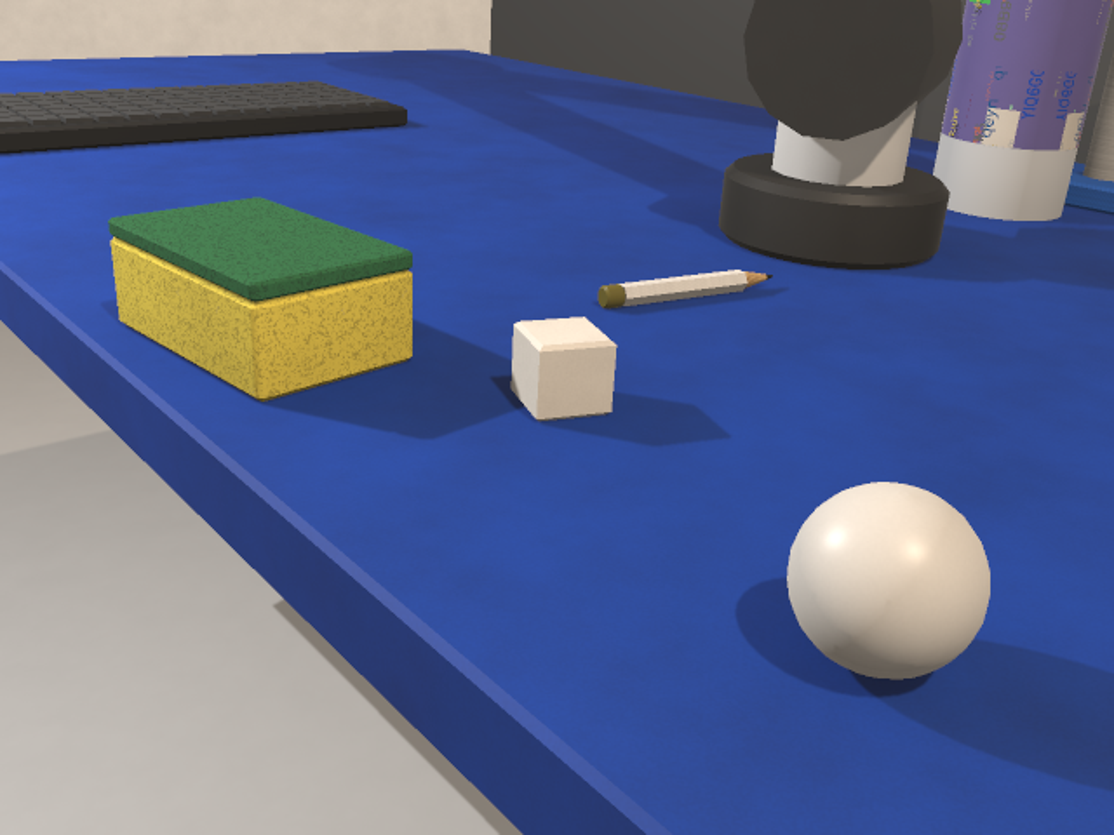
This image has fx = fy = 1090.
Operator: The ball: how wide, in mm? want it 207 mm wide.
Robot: 38 mm
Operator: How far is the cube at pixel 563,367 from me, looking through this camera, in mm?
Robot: 329 mm
